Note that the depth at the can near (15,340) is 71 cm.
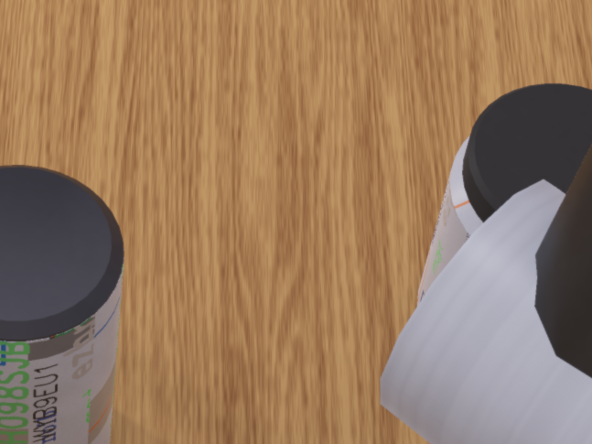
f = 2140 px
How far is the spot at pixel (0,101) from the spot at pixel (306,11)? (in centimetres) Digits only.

15

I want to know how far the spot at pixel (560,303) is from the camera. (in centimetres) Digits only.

60.8

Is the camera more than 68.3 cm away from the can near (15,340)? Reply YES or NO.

YES

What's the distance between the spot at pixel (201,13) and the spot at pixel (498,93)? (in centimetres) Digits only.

14.1

